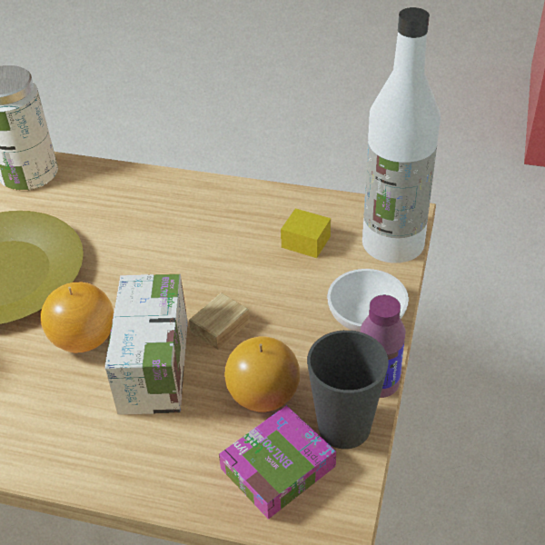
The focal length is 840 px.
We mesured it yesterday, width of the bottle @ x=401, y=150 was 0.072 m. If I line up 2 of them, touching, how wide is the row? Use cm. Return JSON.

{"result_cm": 14.4}

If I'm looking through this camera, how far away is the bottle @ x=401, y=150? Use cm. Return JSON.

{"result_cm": 88.9}

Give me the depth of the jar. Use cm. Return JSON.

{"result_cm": 104}

